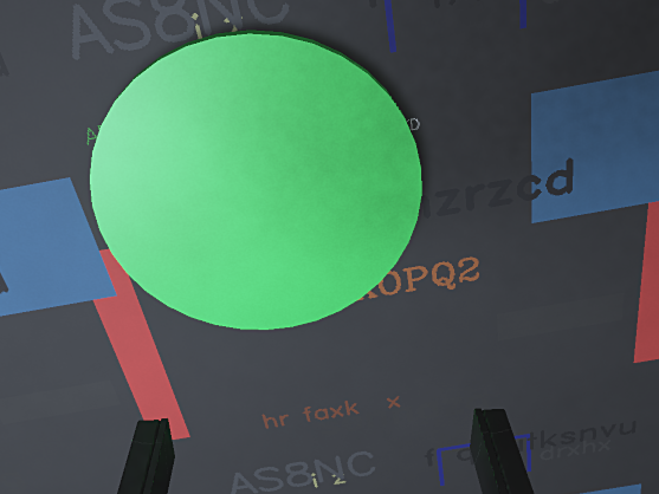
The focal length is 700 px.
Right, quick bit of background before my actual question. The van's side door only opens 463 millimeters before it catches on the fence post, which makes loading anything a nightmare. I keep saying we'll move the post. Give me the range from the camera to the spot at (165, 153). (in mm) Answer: 206 millimeters
